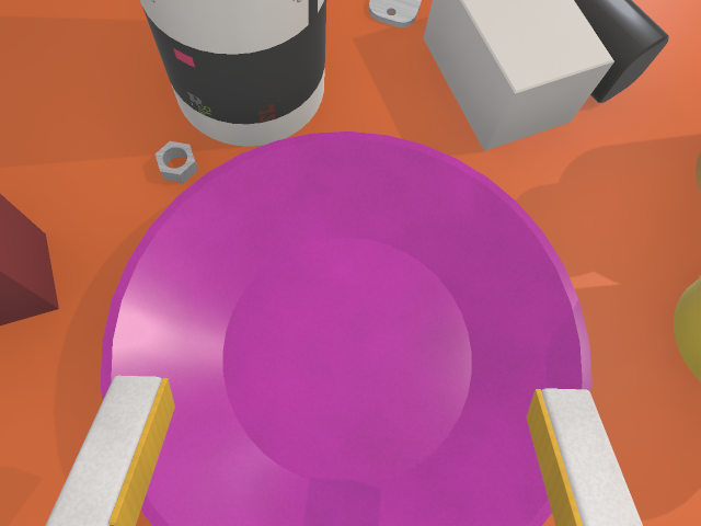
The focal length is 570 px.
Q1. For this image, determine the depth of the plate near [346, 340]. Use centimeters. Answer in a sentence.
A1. The range from the camera to the plate near [346, 340] is 19.2 centimetres.

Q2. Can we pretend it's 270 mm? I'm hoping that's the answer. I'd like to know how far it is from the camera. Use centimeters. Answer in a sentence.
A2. Seen from the camera, the plate near [346, 340] lies at a depth of 19.2 centimetres.

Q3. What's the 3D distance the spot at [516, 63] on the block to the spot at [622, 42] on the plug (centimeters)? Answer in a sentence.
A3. A string stretched from the spot at [516, 63] on the block to the spot at [622, 42] on the plug would measure 4.8 centimetres.

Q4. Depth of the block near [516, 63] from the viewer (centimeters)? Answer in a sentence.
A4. The distance between the lens and the block near [516, 63] is 19.4 centimetres.

